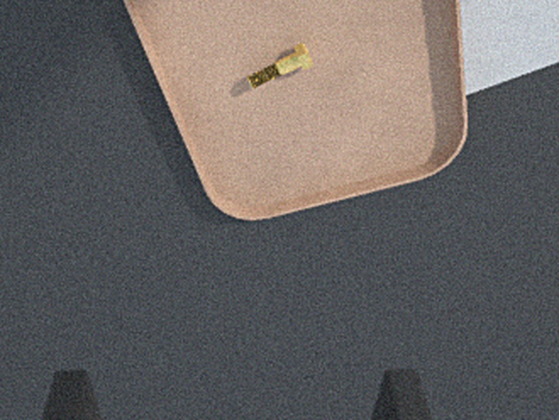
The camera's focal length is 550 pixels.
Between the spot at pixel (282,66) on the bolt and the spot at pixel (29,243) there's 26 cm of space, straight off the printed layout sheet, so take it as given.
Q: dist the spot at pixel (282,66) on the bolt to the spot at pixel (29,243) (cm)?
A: 26 cm
